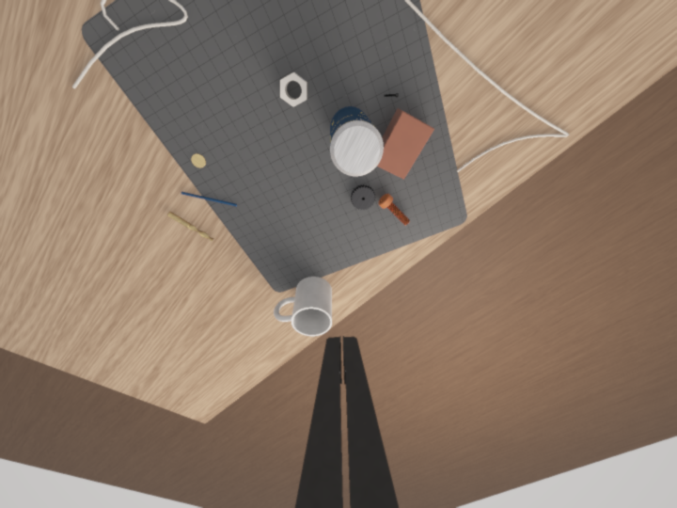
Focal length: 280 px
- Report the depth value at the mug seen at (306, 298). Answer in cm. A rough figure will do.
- The depth is 48 centimetres.
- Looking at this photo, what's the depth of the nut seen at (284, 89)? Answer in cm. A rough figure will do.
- About 35 centimetres.
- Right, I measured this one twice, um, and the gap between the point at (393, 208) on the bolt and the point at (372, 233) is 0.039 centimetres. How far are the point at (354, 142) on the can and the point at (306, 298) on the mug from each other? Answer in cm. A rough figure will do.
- About 28 centimetres, straight-line.
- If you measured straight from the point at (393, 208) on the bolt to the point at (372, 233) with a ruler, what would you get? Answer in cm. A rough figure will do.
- It looks closer to 6 centimetres, so I'd double-check that 0.039 centimetres.
